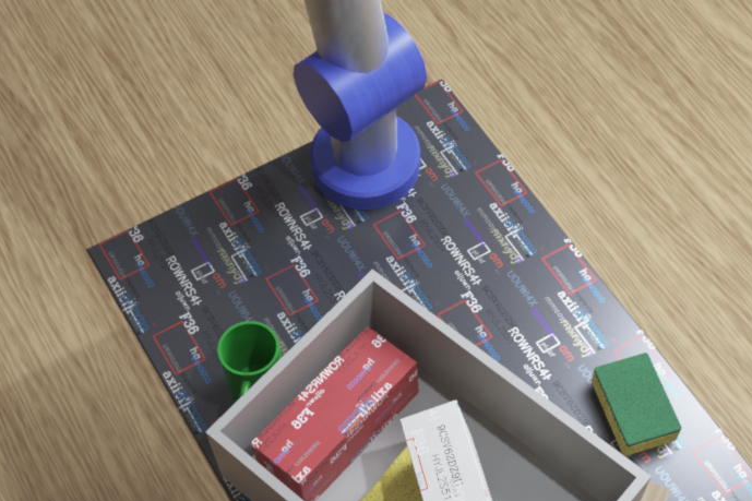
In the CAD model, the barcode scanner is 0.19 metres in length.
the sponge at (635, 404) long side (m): 0.11
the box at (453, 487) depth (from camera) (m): 1.23
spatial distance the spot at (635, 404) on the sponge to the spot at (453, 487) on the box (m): 0.28
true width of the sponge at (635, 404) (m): 0.07
